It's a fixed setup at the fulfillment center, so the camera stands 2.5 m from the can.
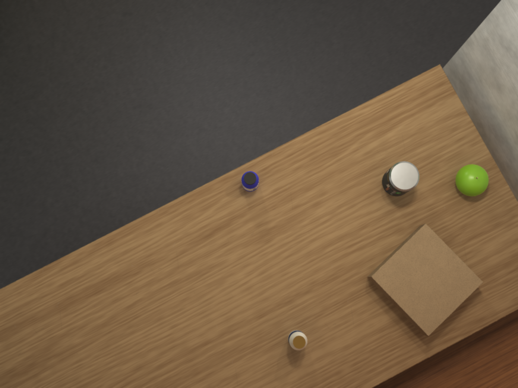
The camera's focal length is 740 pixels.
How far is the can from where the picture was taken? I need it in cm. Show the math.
Depth ≈ 250.0 cm (from the question)
Answer: 250.0 cm
